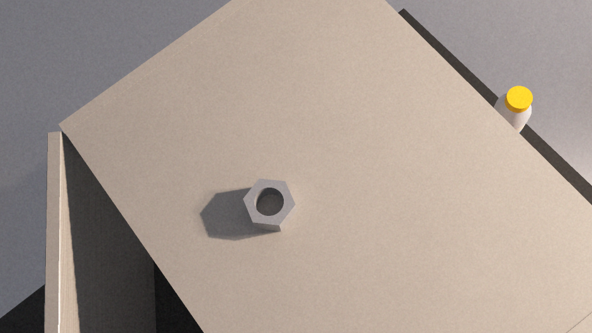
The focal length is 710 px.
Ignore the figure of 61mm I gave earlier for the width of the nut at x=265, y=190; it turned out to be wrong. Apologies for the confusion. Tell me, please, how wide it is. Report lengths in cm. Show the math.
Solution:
Depth ≈ 59.2 cm
Edges: (249, 213), (291, 195)
Size in the image = sqrt((291 - 249)^2 + (213 - 195)^2) = 46 px
Real size = depth * size in the image / focal length = 59.2 * 46 / 710 = 3.8 cm
